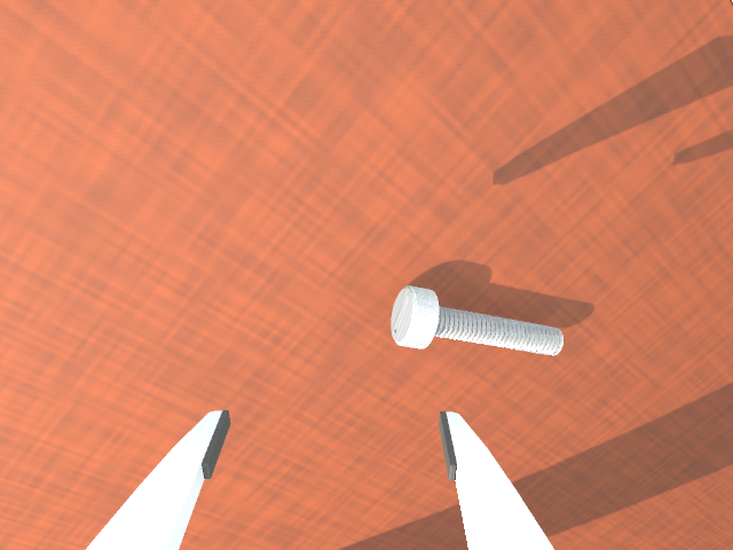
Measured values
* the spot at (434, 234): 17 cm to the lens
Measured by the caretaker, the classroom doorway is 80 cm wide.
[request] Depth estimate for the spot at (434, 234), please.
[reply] 17 cm.
